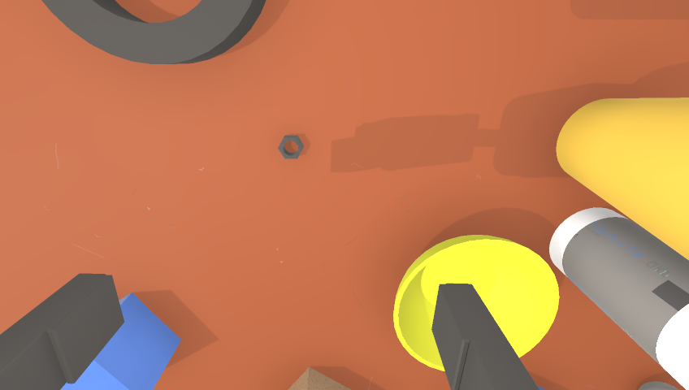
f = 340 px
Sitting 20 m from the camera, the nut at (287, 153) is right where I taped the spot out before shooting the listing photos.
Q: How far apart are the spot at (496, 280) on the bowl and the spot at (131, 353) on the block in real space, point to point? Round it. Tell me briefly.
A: They're about 25cm apart.
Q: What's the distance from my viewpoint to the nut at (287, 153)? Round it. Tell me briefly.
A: I think there's been a mix-up: it looks like 20cm, not 20 m.
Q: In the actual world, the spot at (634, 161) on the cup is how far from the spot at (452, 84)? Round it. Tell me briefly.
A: Approximately 9cm.
